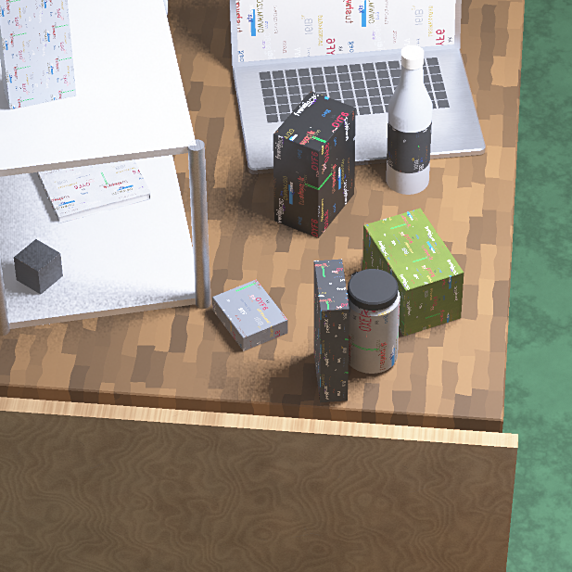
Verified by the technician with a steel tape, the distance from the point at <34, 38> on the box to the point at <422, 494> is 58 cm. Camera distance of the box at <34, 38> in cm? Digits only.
226
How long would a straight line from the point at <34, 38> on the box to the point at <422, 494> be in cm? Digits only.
58
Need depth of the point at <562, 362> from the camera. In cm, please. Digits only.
302
